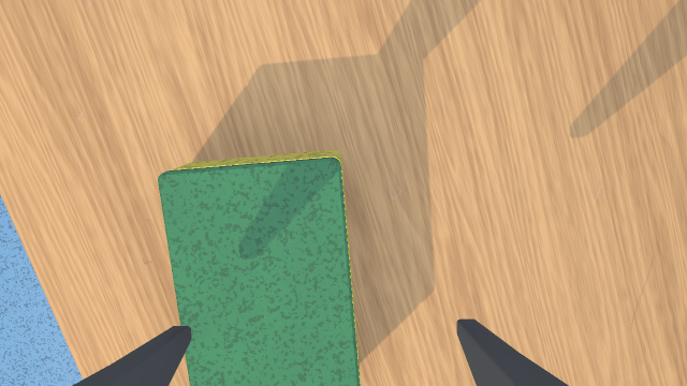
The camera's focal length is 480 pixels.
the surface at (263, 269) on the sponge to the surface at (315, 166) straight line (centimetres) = 4.5
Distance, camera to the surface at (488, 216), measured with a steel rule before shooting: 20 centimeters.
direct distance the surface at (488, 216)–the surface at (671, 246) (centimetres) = 7.9
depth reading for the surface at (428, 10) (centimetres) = 18.5
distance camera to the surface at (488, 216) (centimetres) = 20
